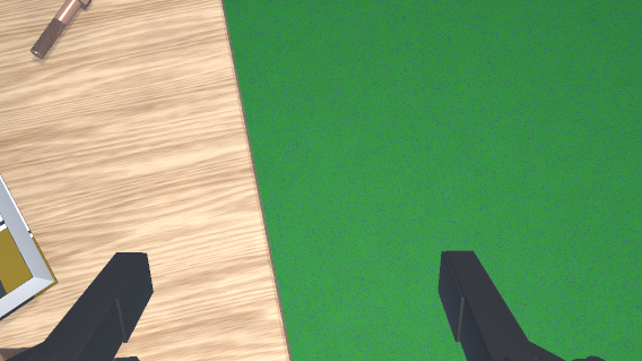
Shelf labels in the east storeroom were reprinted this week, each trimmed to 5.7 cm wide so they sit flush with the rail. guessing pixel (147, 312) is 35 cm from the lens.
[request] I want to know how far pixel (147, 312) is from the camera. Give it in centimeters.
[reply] 35.3 cm
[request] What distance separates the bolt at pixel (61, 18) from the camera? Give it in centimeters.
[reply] 41.3 cm
